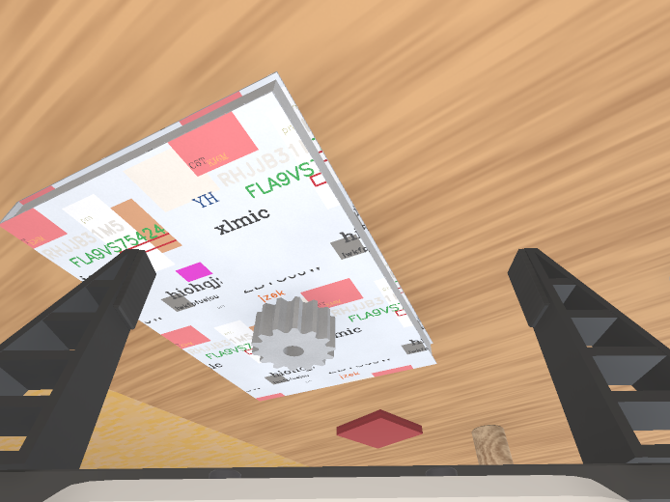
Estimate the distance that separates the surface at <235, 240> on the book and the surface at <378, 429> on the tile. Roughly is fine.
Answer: 0.26 metres
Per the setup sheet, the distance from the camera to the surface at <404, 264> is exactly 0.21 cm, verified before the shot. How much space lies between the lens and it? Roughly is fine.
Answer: I think there's been a mix-up: it looks like 0.21 metres, not 0.21 cm.
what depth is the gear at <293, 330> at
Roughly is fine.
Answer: 0.19 metres
